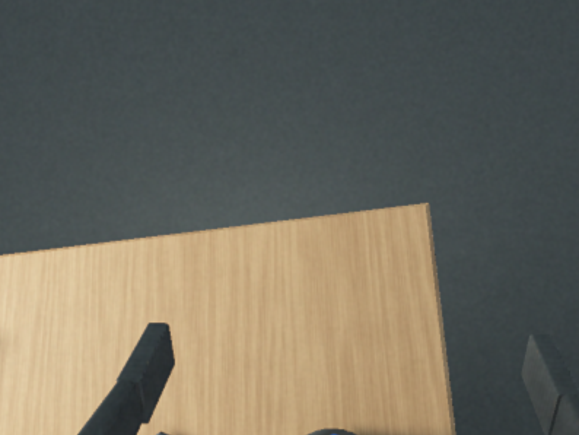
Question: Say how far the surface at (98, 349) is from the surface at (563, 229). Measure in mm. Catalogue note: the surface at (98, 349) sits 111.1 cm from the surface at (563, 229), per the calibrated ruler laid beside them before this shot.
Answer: 1111

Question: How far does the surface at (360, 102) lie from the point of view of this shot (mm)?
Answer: 1387

